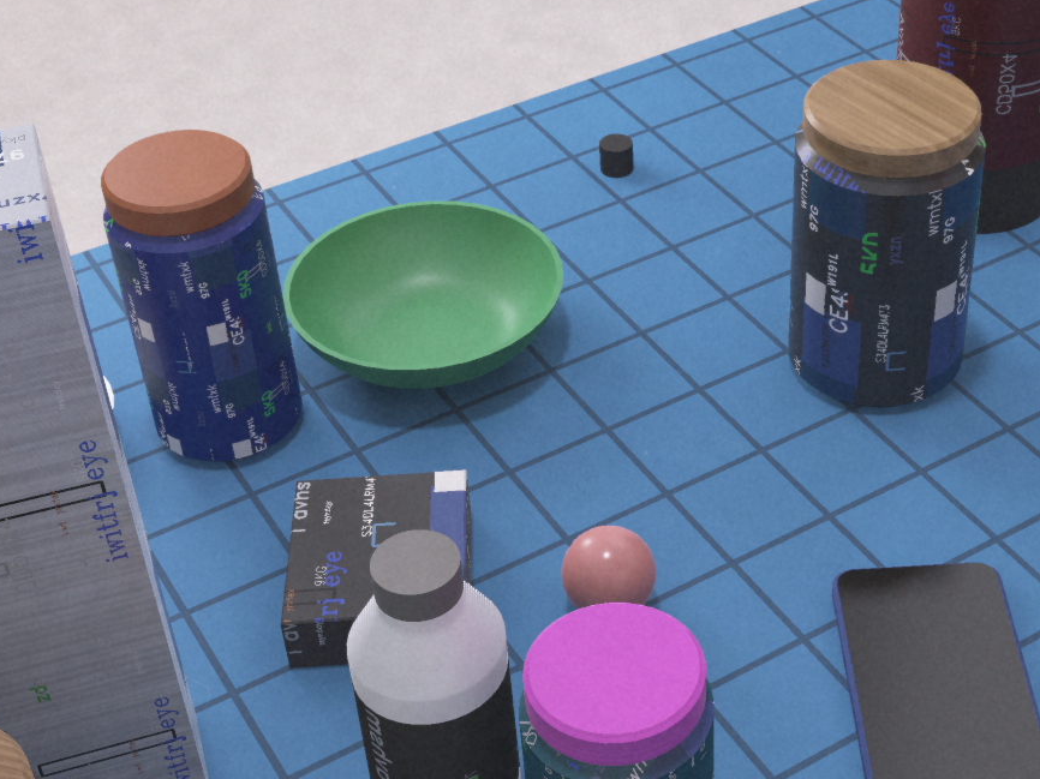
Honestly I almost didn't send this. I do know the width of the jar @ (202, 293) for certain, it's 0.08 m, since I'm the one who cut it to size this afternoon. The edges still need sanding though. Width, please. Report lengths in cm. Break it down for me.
Actual size = 8.0 cm, as given
Answer: 8.0 cm
